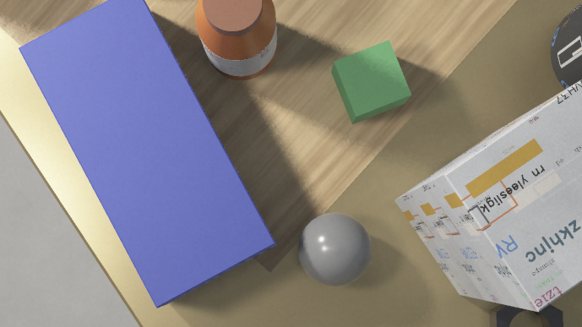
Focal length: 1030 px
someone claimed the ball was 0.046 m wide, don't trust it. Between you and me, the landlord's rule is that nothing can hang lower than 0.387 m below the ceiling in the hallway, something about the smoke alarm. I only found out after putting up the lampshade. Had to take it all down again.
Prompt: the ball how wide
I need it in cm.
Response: 4.1 cm.

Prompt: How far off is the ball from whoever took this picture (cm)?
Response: 57.3 cm.

